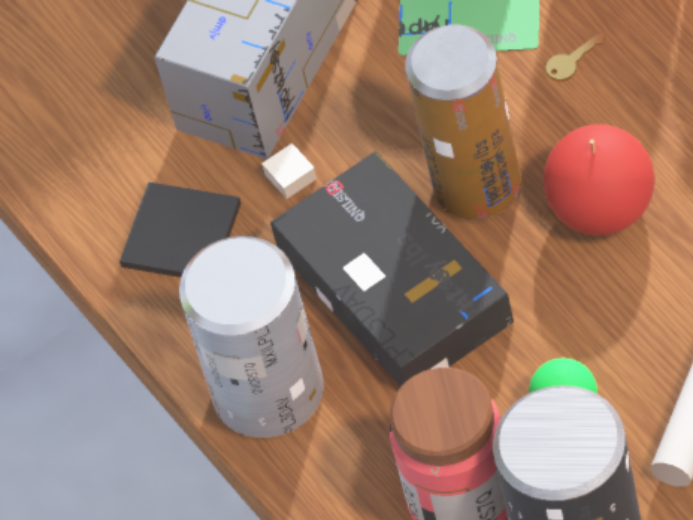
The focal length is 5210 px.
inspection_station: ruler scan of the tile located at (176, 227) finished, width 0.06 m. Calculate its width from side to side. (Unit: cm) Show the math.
Physical span ~ 6.0 cm (your figure)
Answer: 6.0 cm
